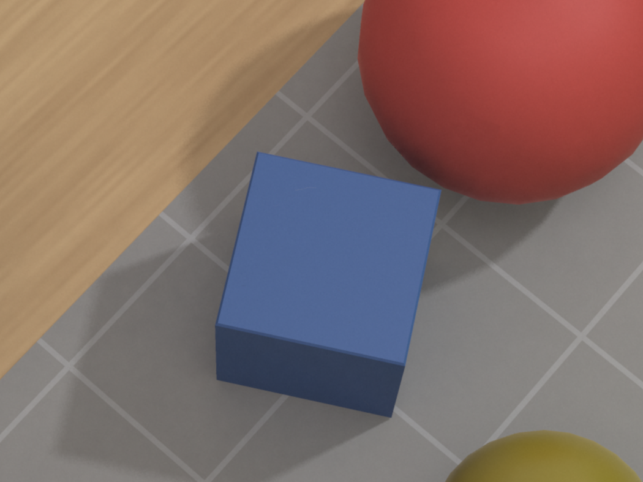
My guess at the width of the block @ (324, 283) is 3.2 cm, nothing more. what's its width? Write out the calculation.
Distance from the camera ≈ 49.3 cm
Edges: (229, 264), (417, 304)
Span in the image = √((417 - 229)² + (304 - 264)²) = 192 px
Focal length ≈ 2050 px
True span = distance from the camera × span in the image / focal length = 49.3 × 192 / 2050 = 4.6 cm
